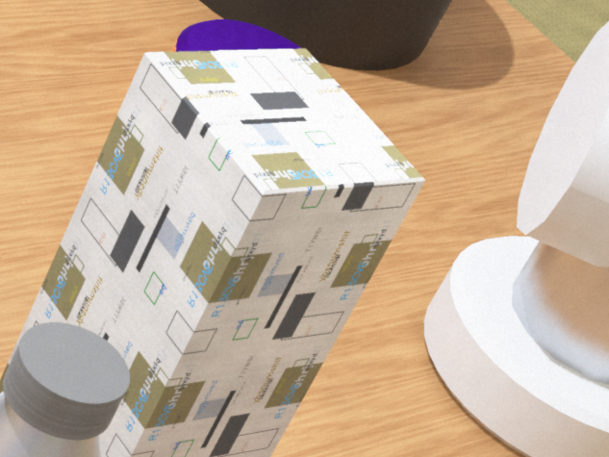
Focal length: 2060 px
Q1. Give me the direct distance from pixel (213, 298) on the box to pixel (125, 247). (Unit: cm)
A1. Around 4.1 cm

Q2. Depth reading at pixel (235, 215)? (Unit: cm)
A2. Around 58.2 cm

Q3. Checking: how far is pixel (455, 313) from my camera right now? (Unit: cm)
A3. Around 90.1 cm

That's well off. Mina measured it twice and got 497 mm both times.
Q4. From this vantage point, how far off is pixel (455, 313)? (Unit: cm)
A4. 49.7 cm

